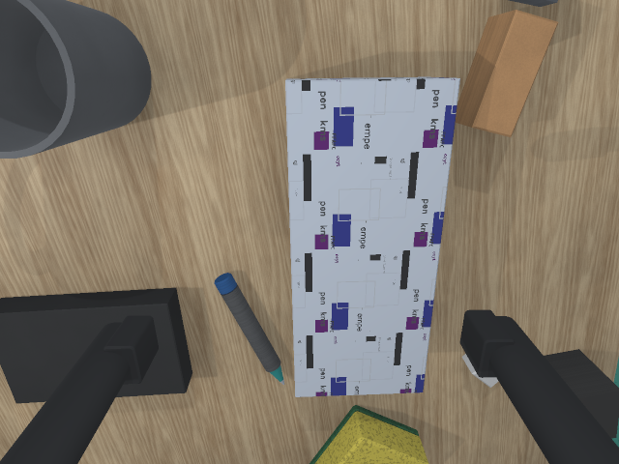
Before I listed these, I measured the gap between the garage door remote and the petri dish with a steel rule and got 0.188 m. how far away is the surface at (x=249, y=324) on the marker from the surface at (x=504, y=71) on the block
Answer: 0.232 m
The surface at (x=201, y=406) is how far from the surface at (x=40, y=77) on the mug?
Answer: 0.271 m
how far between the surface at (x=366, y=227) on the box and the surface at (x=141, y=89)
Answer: 0.152 m
